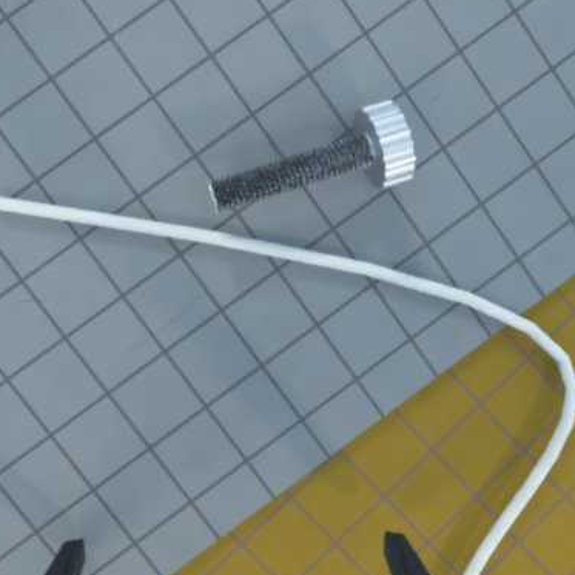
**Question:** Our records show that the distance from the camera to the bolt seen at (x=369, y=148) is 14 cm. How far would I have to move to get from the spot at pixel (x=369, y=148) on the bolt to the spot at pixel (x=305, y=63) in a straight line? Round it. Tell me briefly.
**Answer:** Straight line: 3 cm.

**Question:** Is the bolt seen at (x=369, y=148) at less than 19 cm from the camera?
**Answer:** yes

